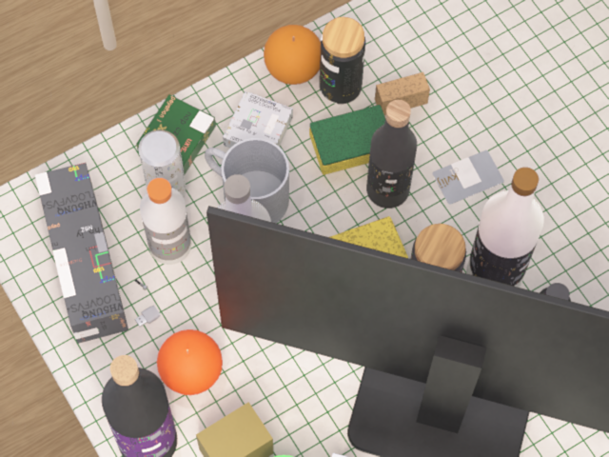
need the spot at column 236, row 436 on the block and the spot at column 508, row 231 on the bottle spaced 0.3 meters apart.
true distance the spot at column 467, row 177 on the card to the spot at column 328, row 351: 0.4 meters.
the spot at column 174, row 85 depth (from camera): 3.2 meters.
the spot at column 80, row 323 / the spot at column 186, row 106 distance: 0.4 meters.
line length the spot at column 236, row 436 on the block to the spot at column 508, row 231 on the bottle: 0.4 meters.
